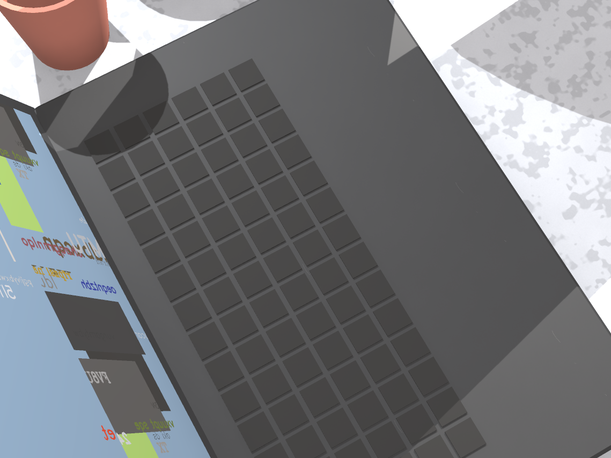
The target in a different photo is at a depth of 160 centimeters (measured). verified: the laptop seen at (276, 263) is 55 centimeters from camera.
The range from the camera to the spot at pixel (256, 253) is 55.3 centimeters.
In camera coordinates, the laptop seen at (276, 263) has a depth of 55 centimeters.
